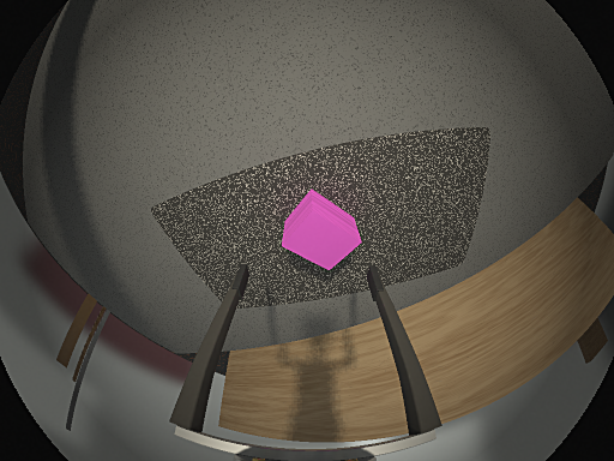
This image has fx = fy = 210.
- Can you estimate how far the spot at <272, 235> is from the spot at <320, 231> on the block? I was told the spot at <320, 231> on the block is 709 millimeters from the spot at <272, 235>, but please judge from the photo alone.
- 70 millimeters.
